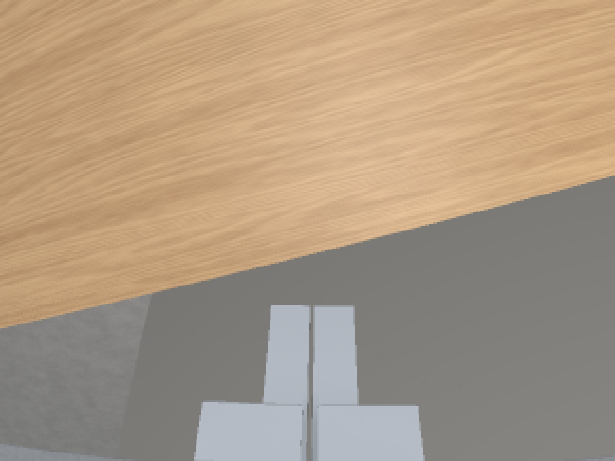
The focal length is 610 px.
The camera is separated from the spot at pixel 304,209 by 51 cm.
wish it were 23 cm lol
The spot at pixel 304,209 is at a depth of 51 cm.
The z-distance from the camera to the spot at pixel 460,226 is 93 cm.
